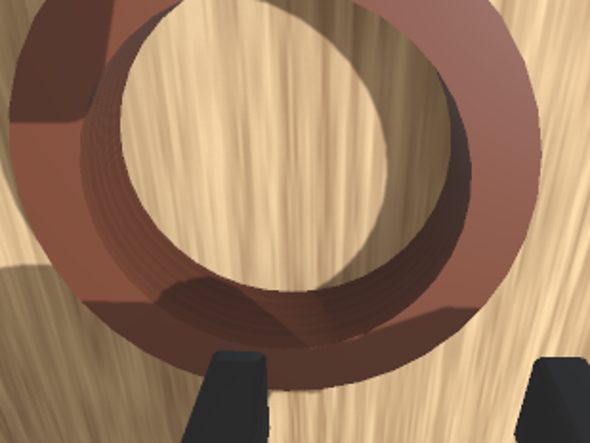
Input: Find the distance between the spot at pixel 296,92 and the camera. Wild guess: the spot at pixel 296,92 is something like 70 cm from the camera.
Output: roughly 13 cm
